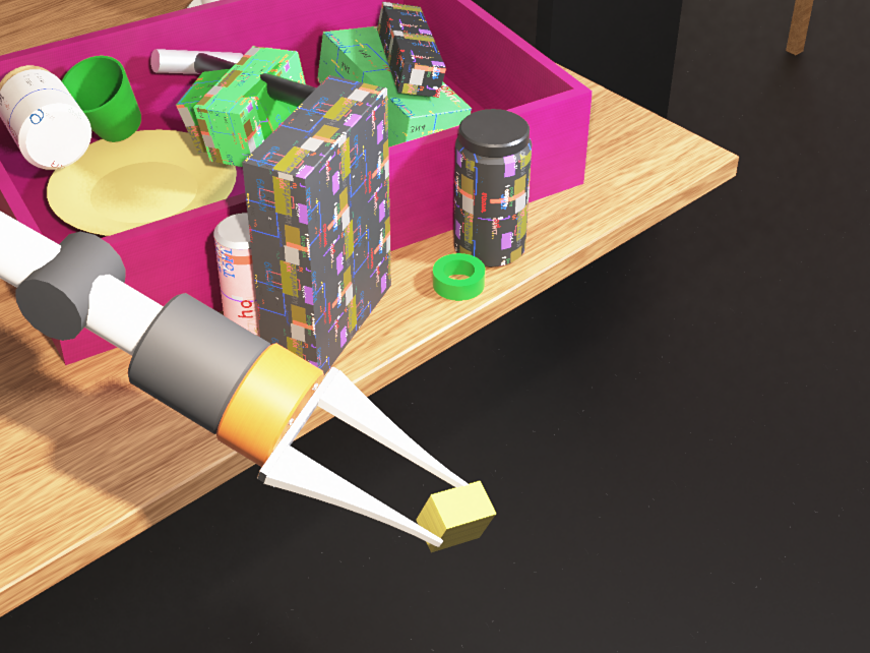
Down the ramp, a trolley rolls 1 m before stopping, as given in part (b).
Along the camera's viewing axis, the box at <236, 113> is 1.34 m out.
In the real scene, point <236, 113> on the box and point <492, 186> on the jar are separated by 0.28 m, point to point.
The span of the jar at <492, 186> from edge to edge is 0.07 m.
